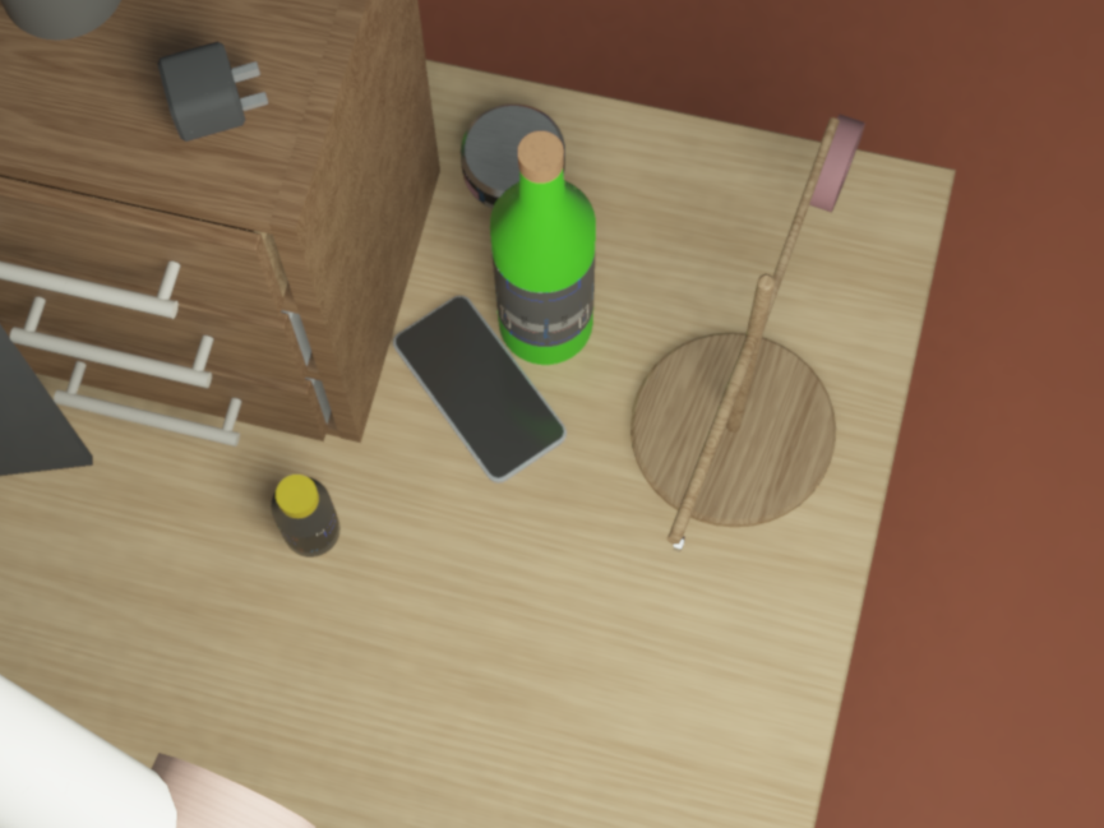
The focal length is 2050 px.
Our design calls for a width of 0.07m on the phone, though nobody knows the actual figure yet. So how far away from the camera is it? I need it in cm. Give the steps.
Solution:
Physical span: about 7.3 cm
Edge pixels: (442, 415), (516, 361)
Span in pixels = sqrt((516 - 442)^2 + (415 - 361)^2) = 92 px
Distance from the camera = focal length * physical span / span in pixels = 2050 * 7.3 / 92 = 162.7 cm
